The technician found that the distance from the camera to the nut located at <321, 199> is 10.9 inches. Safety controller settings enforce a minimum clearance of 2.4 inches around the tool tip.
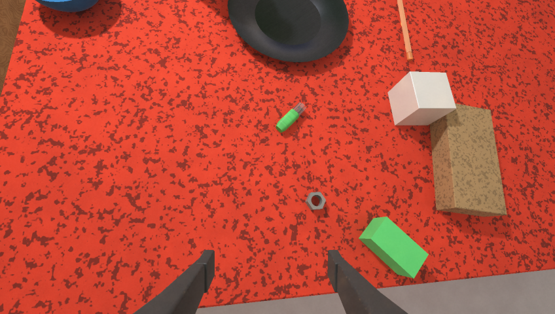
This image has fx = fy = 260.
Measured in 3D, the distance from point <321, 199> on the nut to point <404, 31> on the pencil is 10.9 inches.
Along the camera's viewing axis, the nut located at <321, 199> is 10.9 inches out.
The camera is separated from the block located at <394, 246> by 9.9 inches.
